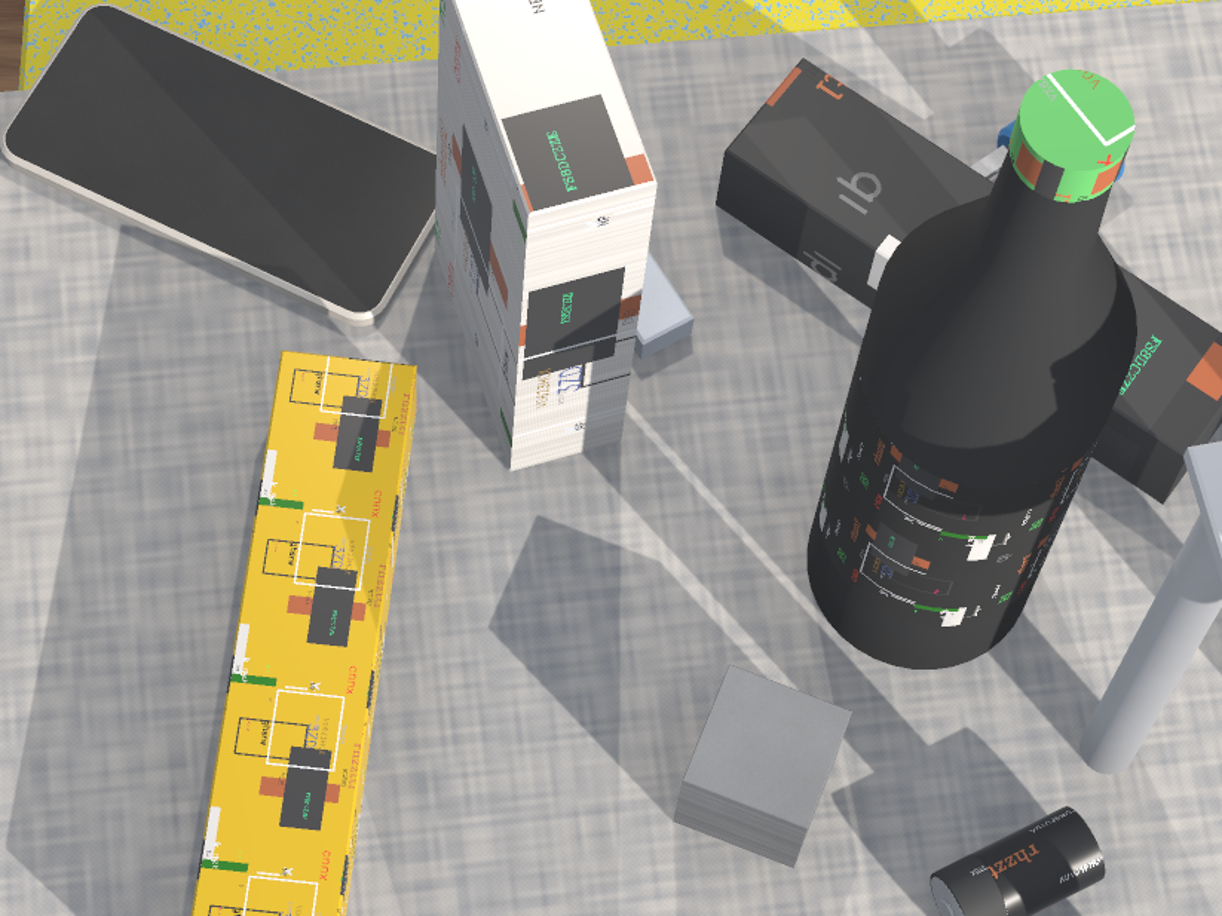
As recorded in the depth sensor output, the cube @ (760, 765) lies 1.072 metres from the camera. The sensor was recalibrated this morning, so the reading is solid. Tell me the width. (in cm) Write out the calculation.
Distance from the camera ≈ 107.2 cm (your figure)
Endpoints: (698, 742), (823, 789)
Size in the image = √((823 - 698)² + (789 - 742)²) = 134 px
Focal length ≈ 3440 px
Physical size = distance from the camera · size in the image / focal length = 107.2 · 134 / 3440 = 4.2 cm
